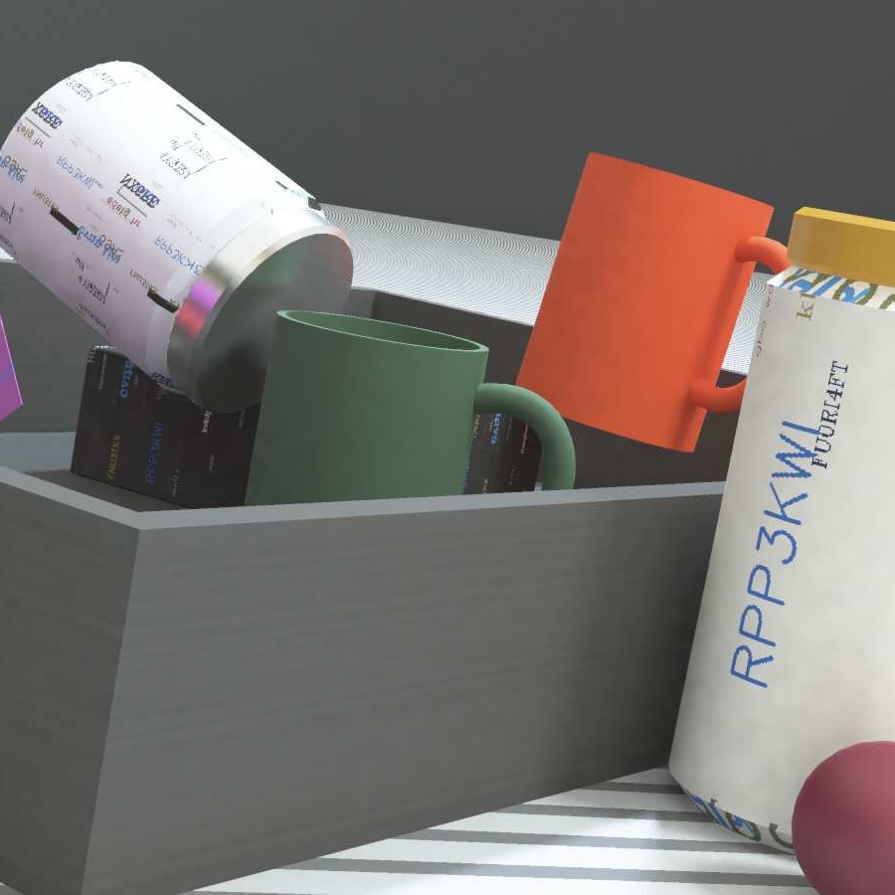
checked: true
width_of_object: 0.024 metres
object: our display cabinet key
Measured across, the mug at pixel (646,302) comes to 0.08 metres.
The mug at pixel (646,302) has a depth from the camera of 0.84 metres.
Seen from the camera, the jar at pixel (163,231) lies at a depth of 0.73 metres.
